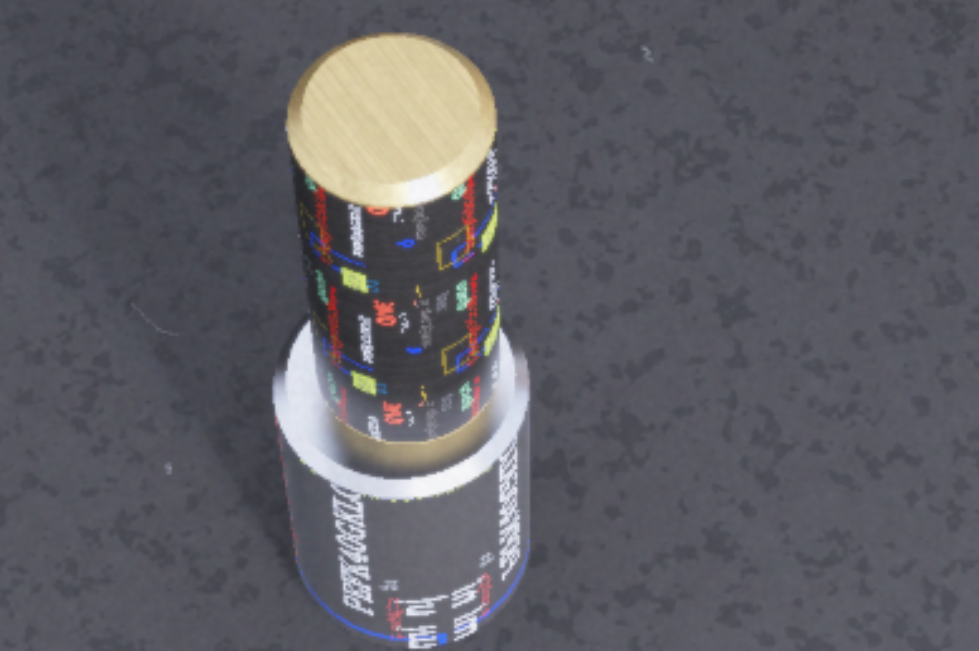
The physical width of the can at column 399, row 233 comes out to 2 inches.
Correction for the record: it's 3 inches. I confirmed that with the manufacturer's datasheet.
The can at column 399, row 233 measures 3 inches across.
